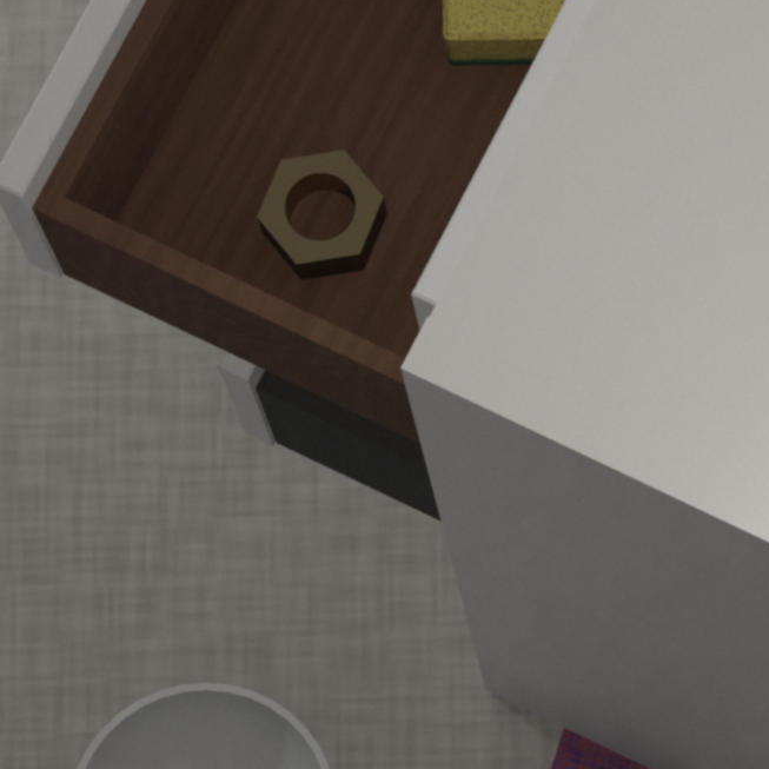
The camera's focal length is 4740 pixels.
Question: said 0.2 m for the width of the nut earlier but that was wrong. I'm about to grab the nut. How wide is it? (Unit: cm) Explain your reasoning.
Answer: Distance ~ 164.9 cm
Endpoints: (260, 224), (384, 205)
Apparent size = sqrt((384 - 260)**2 + (224 - 205)**2) = 125 px
Actual size = distance * apparent size / focal length = 164.9 * 125 / 4740 = 4.3 cm
